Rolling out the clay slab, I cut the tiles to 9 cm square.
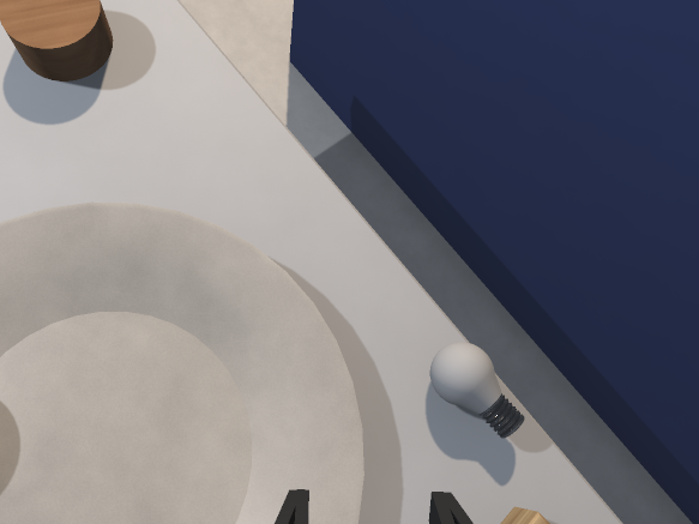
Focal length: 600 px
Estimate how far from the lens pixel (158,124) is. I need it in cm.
35
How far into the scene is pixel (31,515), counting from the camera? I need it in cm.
27.5
